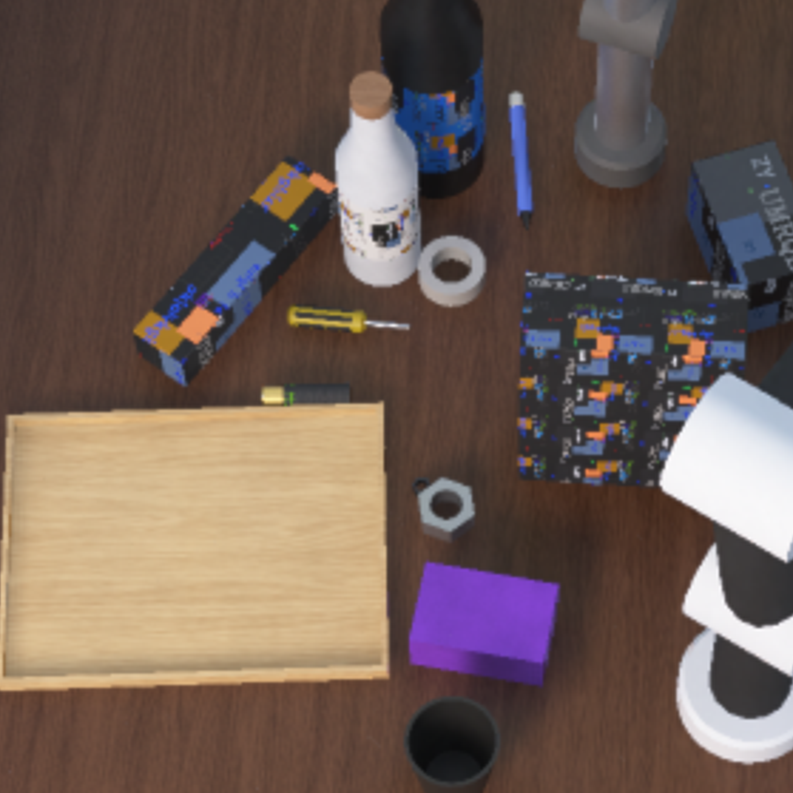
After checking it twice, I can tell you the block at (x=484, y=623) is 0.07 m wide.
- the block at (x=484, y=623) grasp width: 0.07 m
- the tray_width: 0.21 m
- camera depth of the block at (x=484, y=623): 1.58 m
